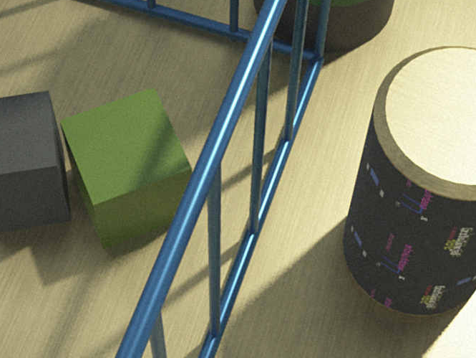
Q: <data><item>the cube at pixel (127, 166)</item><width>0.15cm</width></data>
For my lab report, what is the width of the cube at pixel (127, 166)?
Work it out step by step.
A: 0.15cm can't be right, so I'll go by the picture.
Distance from the camera ≈ 47.0 cm
Endpoints: (78, 185), (181, 146)
Span in the image = √((181 − 78)² + (185 − 146)²) = 110 px
Focal length ≈ 1060 px
Physical span = distance from the camera × span in the image / focal length = 47.0 × 110 / 1060 = 4.9 cm
